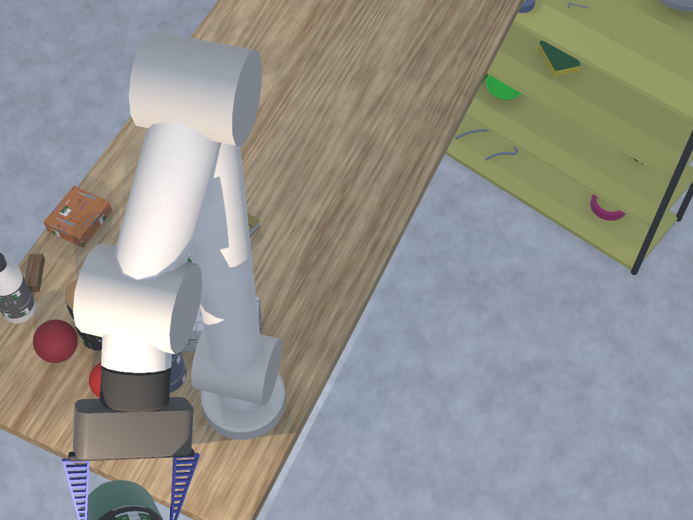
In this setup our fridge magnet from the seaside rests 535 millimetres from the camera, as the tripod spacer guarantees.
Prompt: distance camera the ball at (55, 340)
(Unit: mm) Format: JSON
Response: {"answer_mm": 1513}

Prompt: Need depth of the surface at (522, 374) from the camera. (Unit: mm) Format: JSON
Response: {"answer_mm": 2477}

